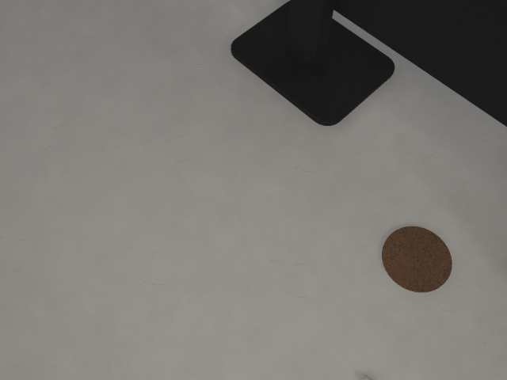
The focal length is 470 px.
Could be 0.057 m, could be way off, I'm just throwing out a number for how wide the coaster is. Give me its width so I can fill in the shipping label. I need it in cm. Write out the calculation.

Depth ≈ 59.3 cm
Opposite edges: (391, 234), (441, 284)
Apparent span = sqrt((441 - 391)^2 + (284 - 234)^2) = 71 px
True span = depth * apparent span / focal length = 59.3 * 71 / 470 = 9.0 cm
